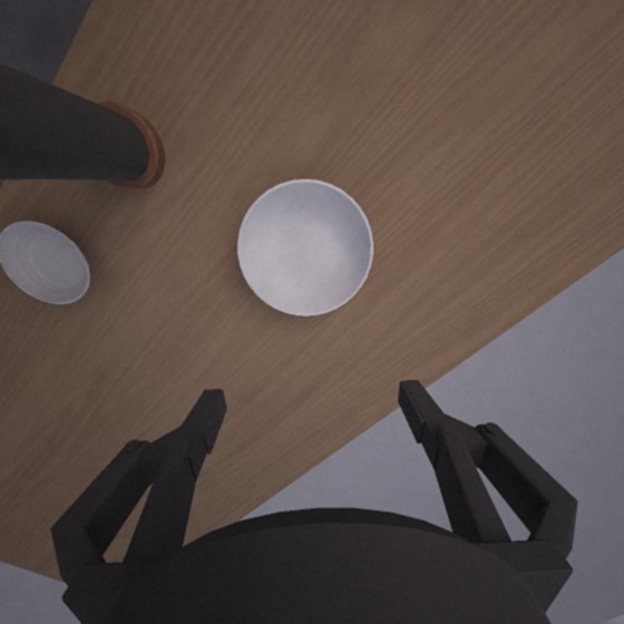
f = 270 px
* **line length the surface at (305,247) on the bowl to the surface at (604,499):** 2690 mm.
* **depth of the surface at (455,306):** 428 mm.
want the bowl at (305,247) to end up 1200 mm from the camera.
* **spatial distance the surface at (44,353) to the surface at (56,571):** 725 mm.
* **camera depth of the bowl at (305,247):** 380 mm.
